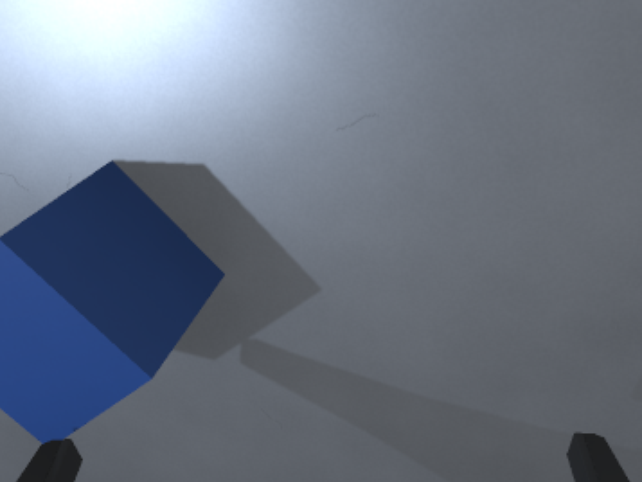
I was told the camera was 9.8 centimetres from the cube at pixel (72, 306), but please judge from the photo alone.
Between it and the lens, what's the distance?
11.4 centimetres

